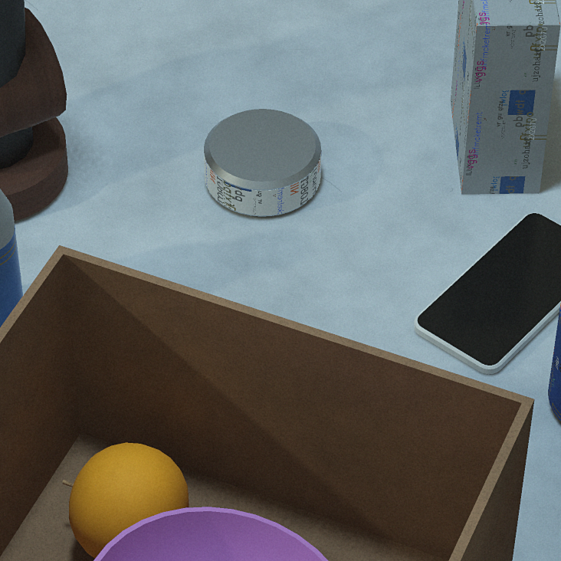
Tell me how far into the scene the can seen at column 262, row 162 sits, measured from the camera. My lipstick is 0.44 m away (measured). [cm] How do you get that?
True size ≈ 8.3 cm
Opposite edges: (204, 162), (320, 162)
Apparent size = 320 - 204 = 116 px
Focal length ≈ 2130 px
Distance from the camera = focal length * true size / apparent size = 2130 * 8.3 / 116 = 152.4 cm
